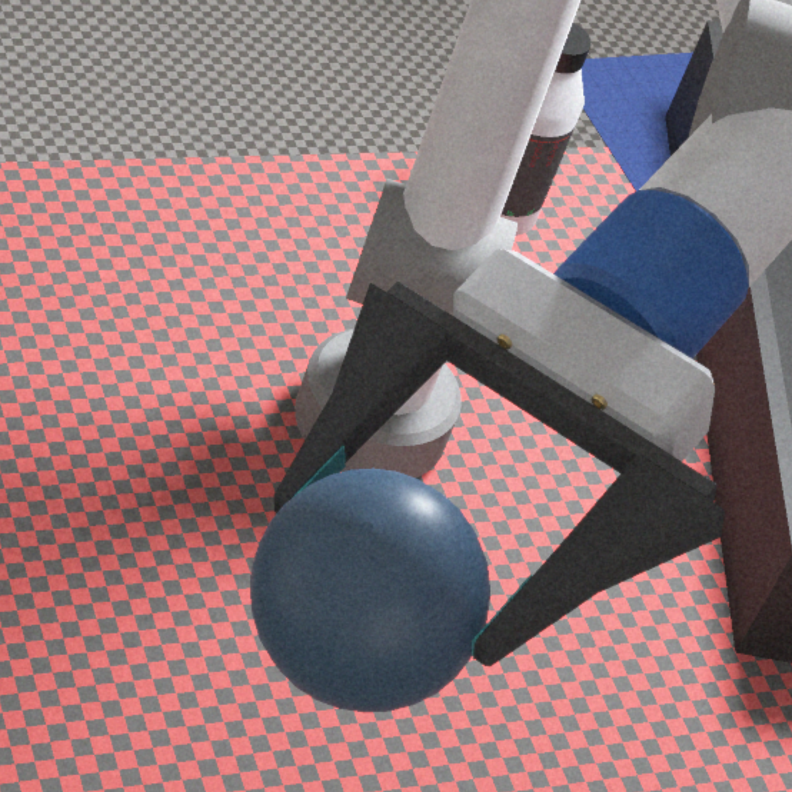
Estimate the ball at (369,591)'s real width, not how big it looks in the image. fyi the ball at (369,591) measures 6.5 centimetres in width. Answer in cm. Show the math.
Real span ≈ 6.5 cm (your figure)
So the width is 6.5 cm.
